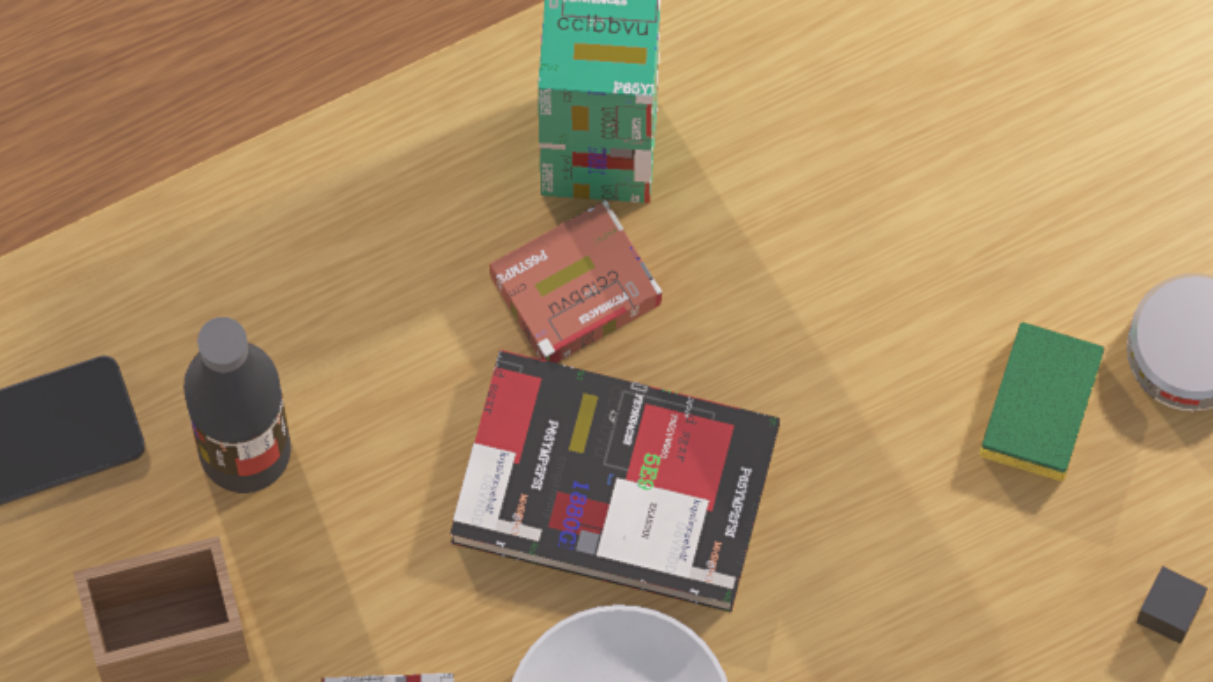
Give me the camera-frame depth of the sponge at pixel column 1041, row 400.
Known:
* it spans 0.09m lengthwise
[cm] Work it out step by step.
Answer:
True size = 9.0 cm (your figure)
Edge pixels: (1021, 467), (1062, 334)
Size in the image = √((1062 - 1021)² + (467 - 334)²) = 139 px
Focal length ≈ 5870 px
Depth = focal length × true size / size in the image = 5870 × 9.0 / 139 = 380.1 cm
